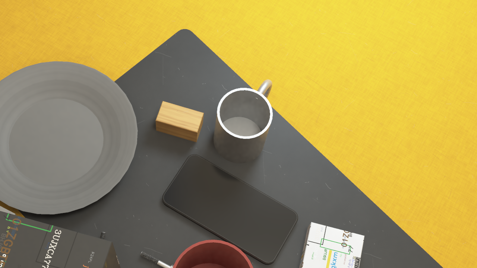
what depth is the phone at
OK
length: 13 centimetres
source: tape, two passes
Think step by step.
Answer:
Physical span ~ 13.0 cm, as given
Edges: (175, 176), (285, 241)
Apparent span = sqrt((285 - 175)**2 + (241 - 176)**2) = 128 px
Focal length ~ 720 px
Distance from the camera = focal length * physical span / apparent span = 720 * 13.0 / 128 = 73.1 cm
